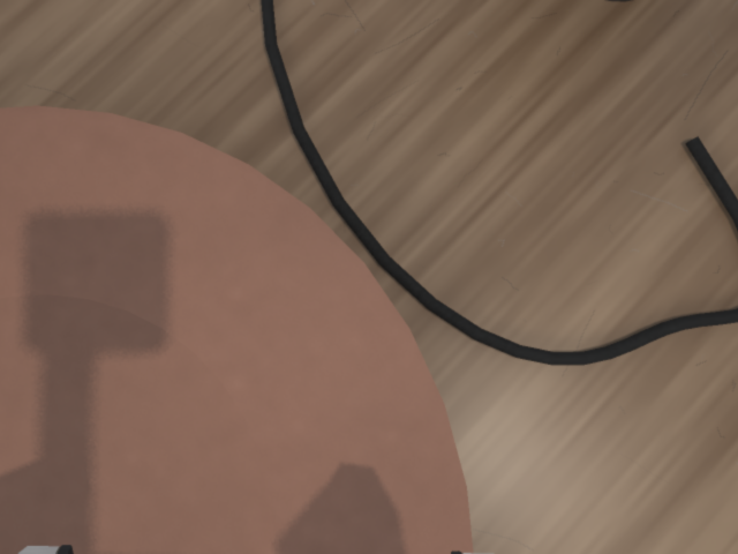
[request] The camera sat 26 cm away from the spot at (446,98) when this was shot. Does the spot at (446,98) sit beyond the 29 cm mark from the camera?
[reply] No.
